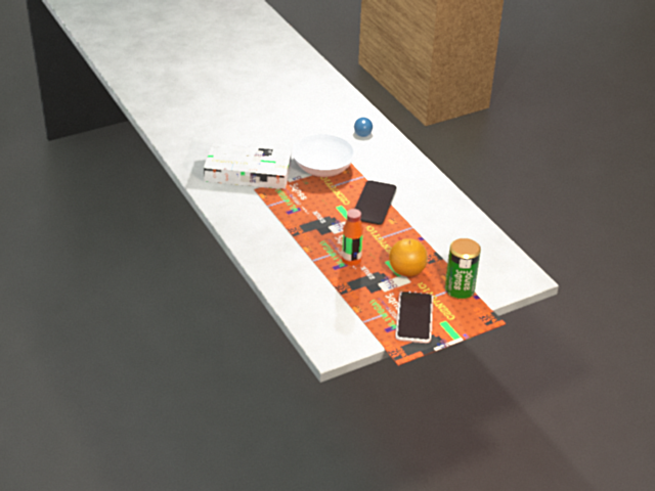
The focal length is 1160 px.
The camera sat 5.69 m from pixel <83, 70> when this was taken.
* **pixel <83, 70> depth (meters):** 5.69
